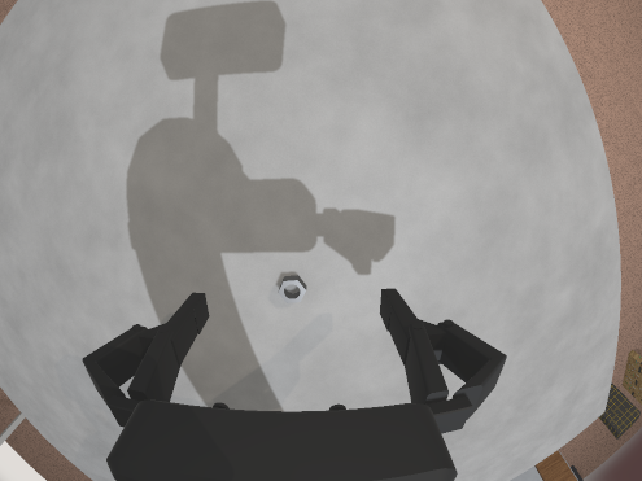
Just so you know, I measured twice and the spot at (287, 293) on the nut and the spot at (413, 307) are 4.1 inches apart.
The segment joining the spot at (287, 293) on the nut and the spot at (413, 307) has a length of 4.1 inches.
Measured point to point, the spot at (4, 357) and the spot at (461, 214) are 26 inches apart.
